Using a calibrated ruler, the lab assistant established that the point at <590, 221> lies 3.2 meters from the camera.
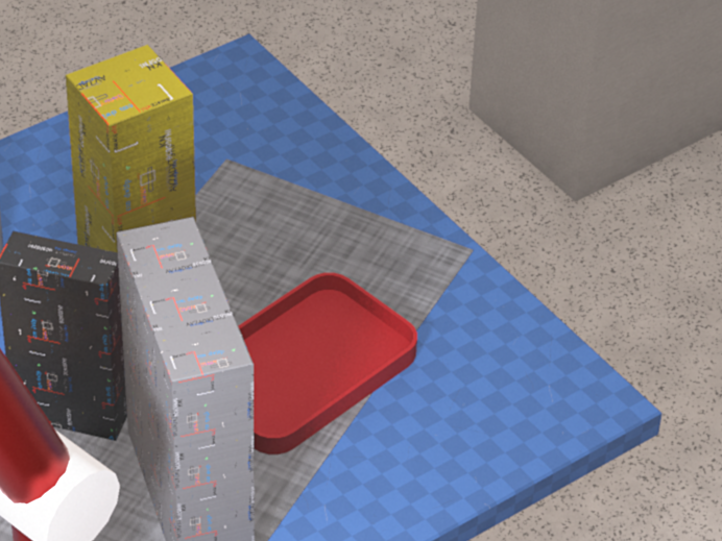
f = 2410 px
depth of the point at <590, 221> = 3.2 meters
